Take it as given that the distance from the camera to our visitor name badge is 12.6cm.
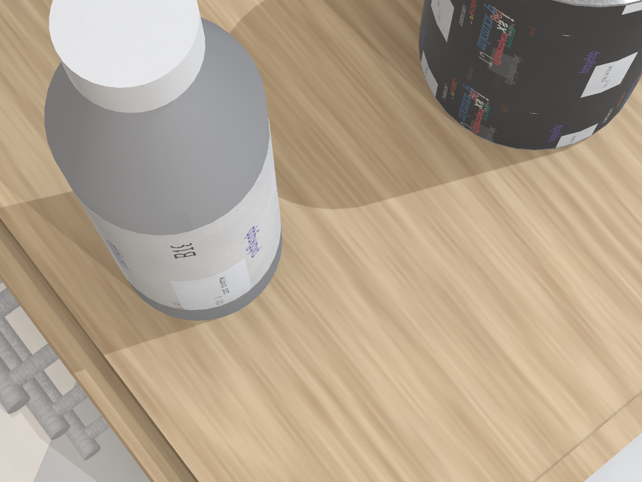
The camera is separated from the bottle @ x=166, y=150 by 27.4cm.
